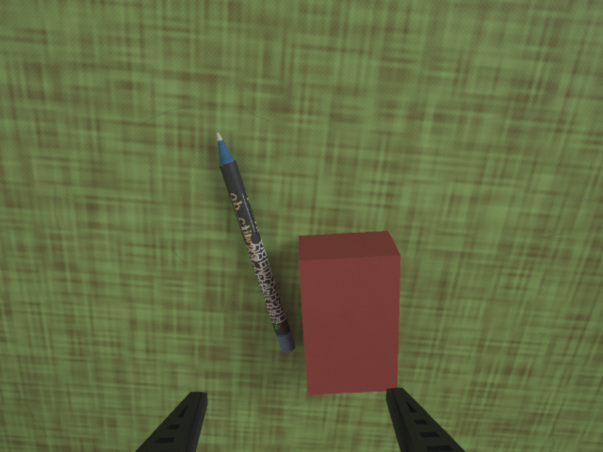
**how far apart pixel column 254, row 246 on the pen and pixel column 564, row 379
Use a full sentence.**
Going straight from pixel column 254, row 246 on the pen to pixel column 564, row 379 covers 227 mm.

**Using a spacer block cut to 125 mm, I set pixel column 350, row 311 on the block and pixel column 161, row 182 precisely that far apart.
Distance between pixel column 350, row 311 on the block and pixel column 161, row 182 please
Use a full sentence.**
A string stretched from pixel column 350, row 311 on the block to pixel column 161, row 182 would measure 125 mm.

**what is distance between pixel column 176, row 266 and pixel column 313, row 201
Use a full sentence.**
A straight line from pixel column 176, row 266 to pixel column 313, row 201 would be 91 mm long.

